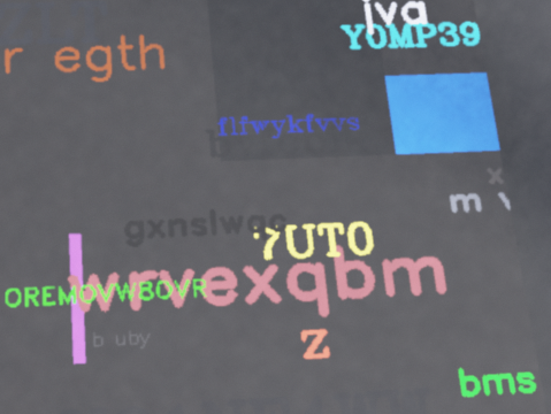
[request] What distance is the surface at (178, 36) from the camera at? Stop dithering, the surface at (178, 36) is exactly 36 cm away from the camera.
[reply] 36 cm
